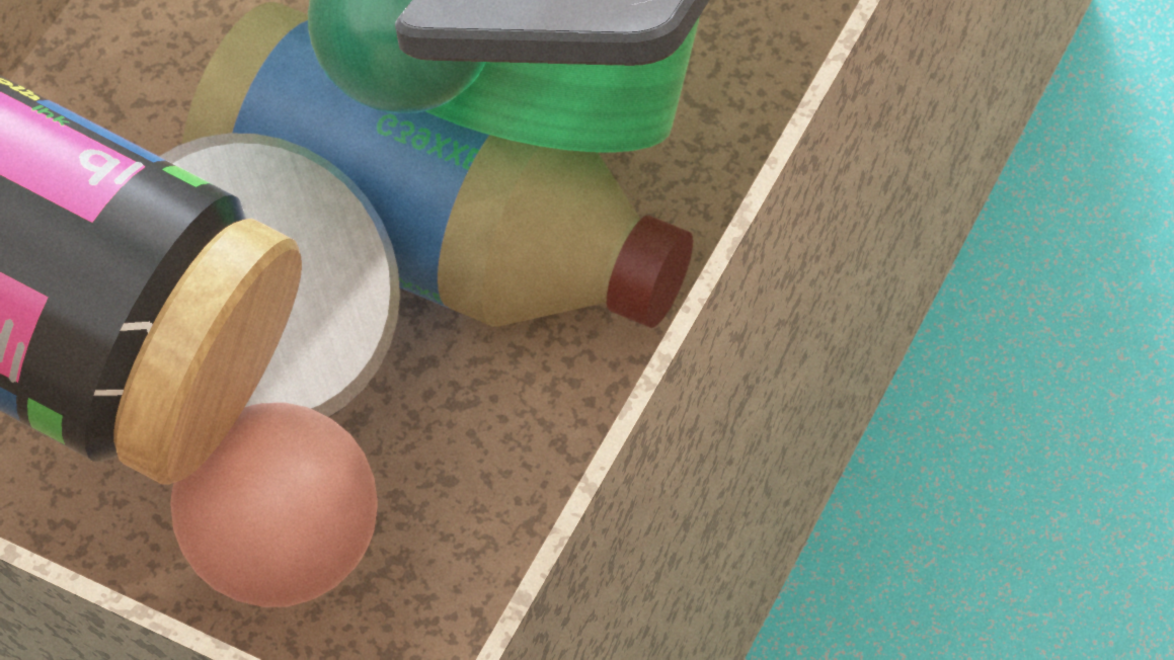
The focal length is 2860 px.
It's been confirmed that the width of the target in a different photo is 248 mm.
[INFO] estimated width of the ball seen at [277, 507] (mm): 53
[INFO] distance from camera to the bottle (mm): 809
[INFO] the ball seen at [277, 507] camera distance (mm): 726
